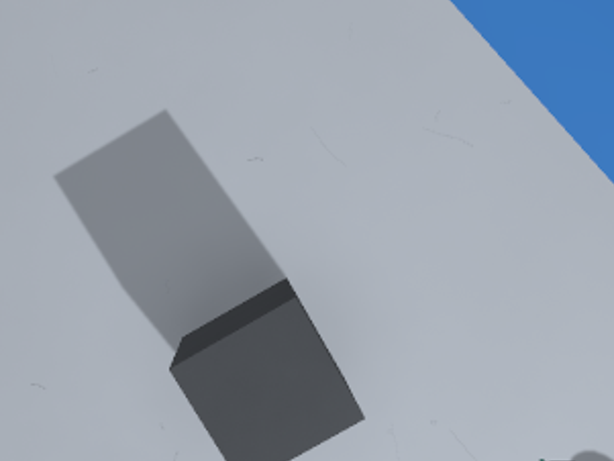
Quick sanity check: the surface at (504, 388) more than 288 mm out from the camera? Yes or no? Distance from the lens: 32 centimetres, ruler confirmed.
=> Yes
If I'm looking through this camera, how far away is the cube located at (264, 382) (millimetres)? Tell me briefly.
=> 253 mm.
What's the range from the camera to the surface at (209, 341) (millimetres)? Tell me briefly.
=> 259 mm.
